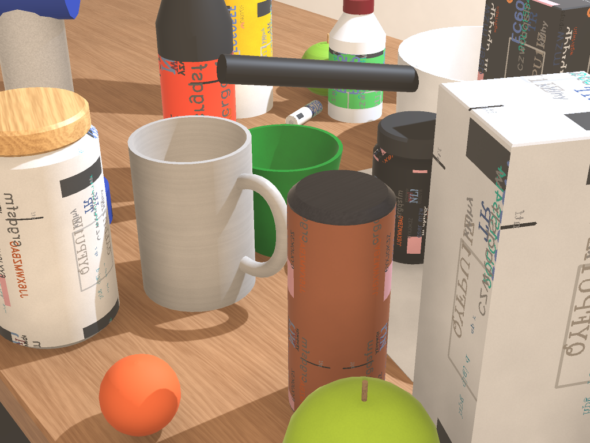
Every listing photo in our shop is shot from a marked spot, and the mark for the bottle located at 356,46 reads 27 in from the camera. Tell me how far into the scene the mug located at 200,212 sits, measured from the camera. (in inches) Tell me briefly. 17.4 in from the camera.
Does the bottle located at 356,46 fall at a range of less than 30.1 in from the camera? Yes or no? yes
